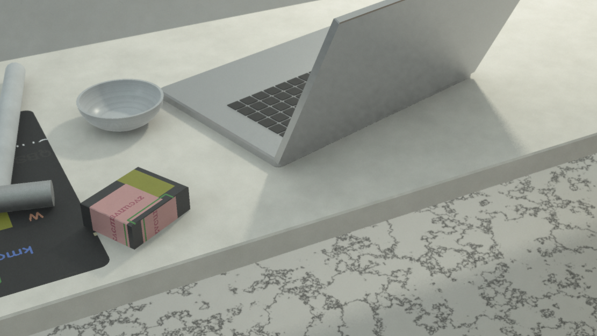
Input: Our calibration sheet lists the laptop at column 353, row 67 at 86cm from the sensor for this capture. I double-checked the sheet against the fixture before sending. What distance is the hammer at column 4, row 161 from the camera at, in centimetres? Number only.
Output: 90.1
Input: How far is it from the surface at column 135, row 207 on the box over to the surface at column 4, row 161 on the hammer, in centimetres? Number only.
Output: 17.9
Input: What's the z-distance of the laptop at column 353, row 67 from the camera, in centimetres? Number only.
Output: 86
